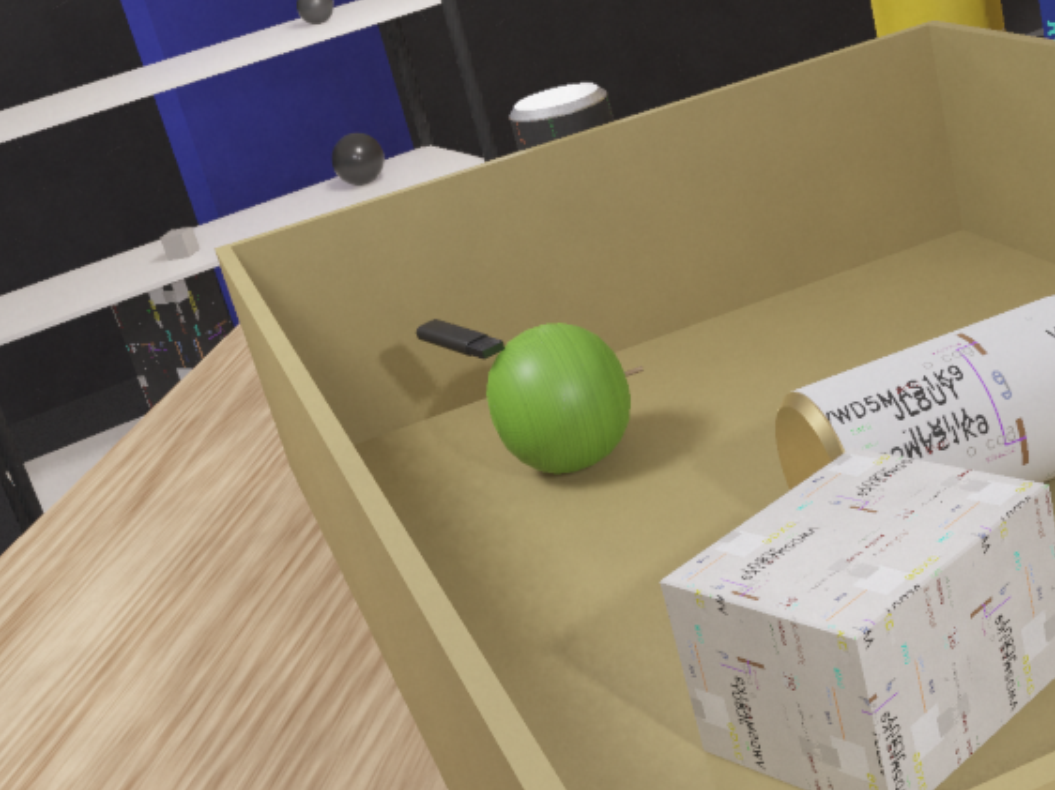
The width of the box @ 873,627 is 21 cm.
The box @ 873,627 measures 21 cm across.
